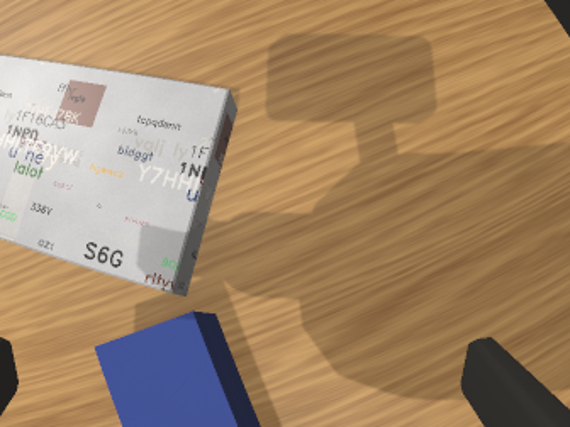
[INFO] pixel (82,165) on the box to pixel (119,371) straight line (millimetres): 83
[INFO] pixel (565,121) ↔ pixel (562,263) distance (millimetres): 63
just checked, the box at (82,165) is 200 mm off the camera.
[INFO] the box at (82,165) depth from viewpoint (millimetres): 200
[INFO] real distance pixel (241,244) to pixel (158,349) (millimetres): 61
